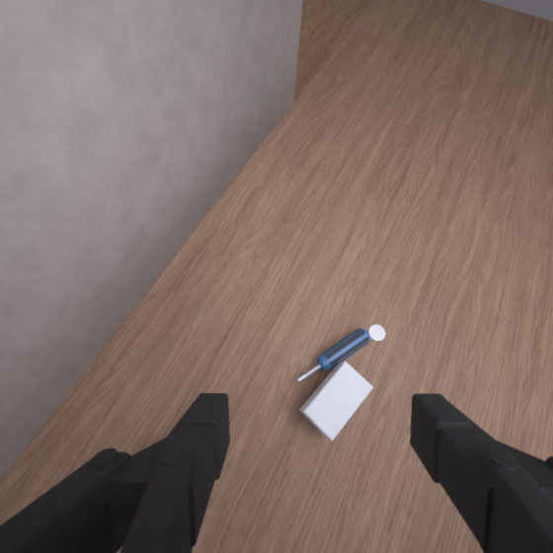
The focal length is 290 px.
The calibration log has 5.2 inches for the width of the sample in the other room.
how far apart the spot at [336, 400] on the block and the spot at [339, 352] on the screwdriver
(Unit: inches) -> 2.3
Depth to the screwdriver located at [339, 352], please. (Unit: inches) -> 13.4
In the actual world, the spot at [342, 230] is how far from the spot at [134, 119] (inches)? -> 17.8
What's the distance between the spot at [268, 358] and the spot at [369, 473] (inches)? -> 6.5
